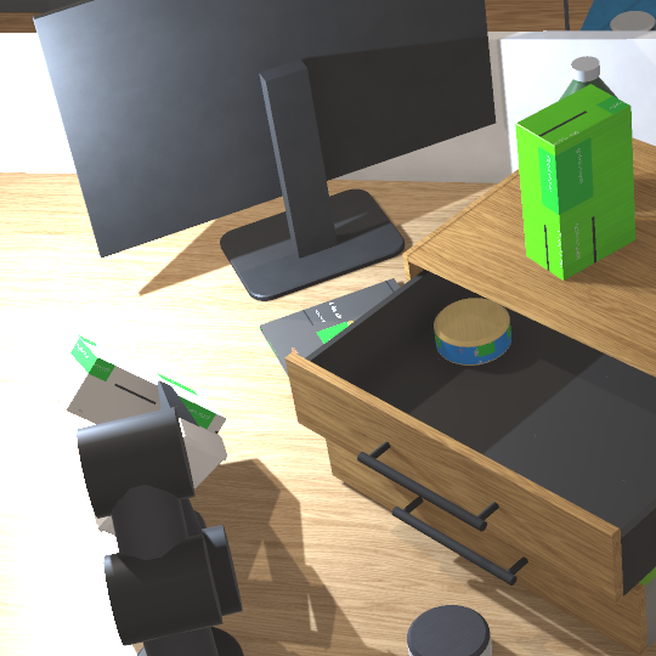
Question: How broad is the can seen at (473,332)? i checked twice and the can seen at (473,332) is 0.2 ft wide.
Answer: 0.2 ft.

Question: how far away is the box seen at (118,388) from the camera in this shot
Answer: 4.7 ft.

